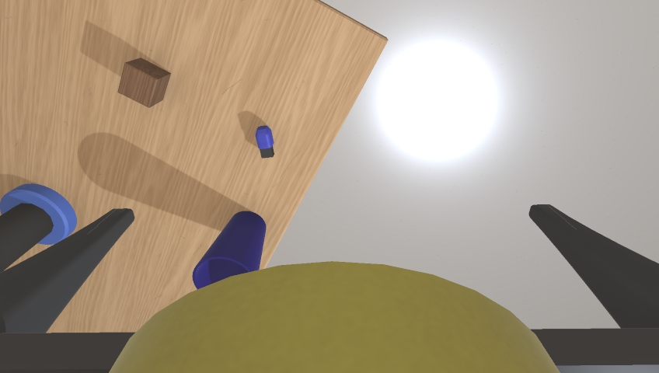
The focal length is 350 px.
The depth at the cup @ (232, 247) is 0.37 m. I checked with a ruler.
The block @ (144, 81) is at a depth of 0.341 m.
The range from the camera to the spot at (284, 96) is 0.374 m.
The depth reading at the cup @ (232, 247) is 0.37 m.
